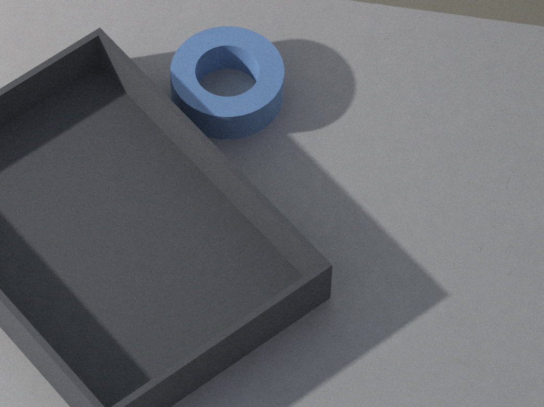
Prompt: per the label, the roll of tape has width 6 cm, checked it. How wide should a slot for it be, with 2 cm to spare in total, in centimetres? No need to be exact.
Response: 8 cm

